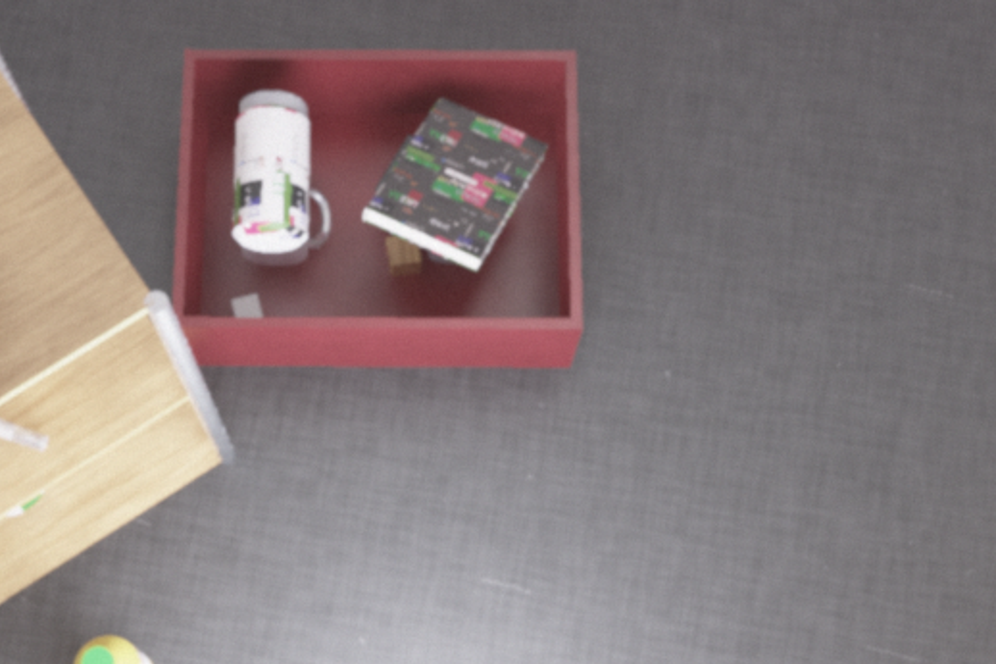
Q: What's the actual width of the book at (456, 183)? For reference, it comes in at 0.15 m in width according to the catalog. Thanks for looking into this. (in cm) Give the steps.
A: True size ≈ 15.0 cm (as stated)
No estimate is needed, so the answer is 15.0 cm.
